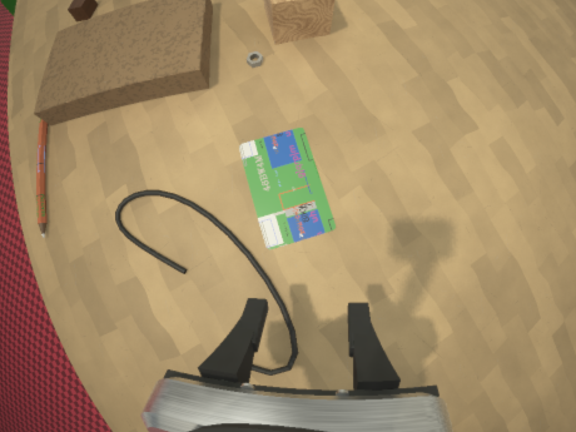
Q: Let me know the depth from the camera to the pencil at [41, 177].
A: I'd say 23.8 cm.
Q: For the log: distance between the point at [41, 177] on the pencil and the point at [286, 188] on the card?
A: Straight line: 24.1 cm.
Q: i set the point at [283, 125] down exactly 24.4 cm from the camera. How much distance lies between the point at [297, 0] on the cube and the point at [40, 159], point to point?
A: Straight line: 28.1 cm.
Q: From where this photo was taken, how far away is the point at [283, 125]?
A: It's 24.4 cm, as stated.
